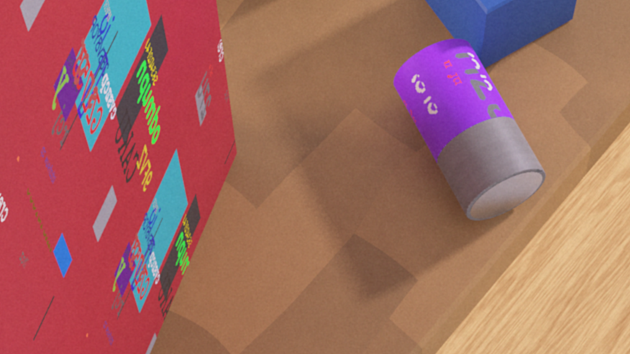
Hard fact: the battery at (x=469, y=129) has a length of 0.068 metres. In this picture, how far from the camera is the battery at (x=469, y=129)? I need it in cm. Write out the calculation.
Real size ≈ 6.8 cm (given)
Edge pixels: (424, 48), (513, 207)
Apparent size = √((513 − 424)² + (207 − 48)²) = 182 px
Focal length ≈ 1730 px
Depth = focal length × real size / apparent size = 1730 × 6.8 / 182 = 64.6 cm
